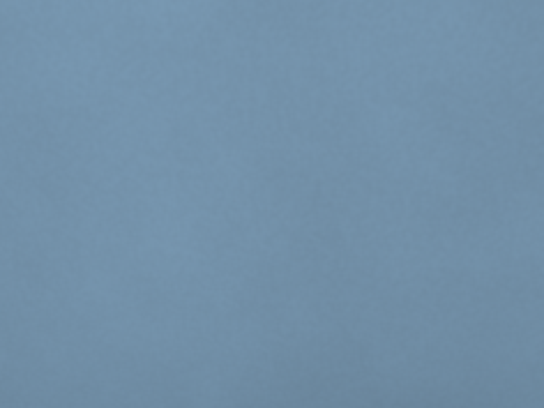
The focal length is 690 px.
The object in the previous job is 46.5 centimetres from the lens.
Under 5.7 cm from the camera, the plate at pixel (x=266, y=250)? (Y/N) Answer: N.
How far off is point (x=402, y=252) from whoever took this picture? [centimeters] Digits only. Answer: 9.1
